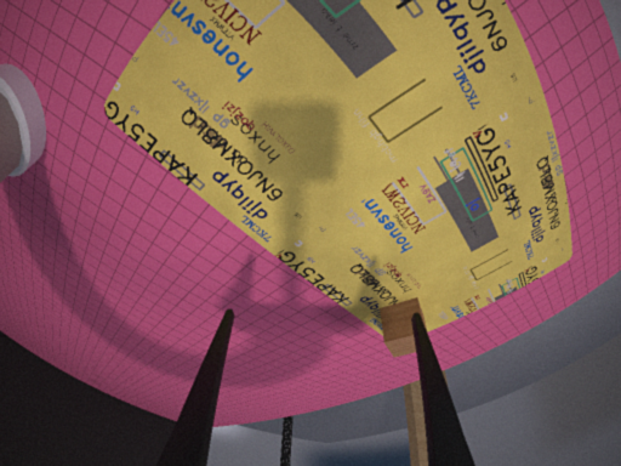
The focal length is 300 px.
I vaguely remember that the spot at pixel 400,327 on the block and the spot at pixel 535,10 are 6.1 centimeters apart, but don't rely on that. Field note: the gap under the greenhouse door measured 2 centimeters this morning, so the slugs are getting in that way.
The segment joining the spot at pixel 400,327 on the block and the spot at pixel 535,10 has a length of 25.4 centimeters.
